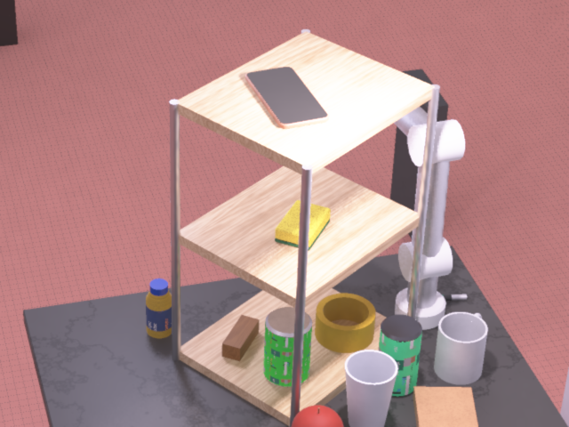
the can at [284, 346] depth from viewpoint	7.9 feet
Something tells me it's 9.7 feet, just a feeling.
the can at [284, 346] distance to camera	7.9 feet
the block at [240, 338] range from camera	8.2 feet
